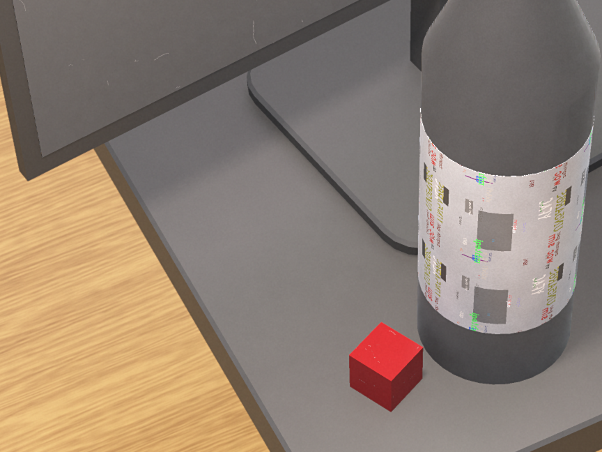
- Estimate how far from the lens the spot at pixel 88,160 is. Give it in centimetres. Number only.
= 210.4
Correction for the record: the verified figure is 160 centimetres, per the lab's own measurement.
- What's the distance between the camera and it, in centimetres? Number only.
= 160
